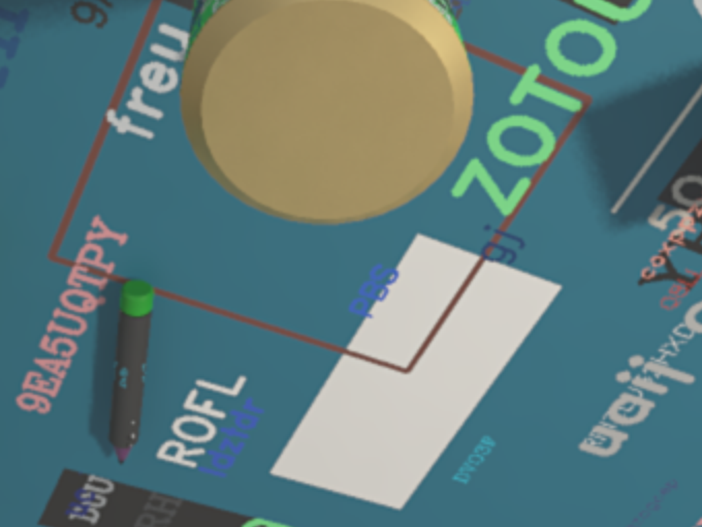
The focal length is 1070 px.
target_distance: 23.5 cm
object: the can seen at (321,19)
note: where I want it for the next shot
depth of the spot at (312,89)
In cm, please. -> 18.7 cm
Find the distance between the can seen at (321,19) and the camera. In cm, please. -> 17.9 cm
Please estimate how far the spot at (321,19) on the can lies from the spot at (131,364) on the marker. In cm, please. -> 23.6 cm
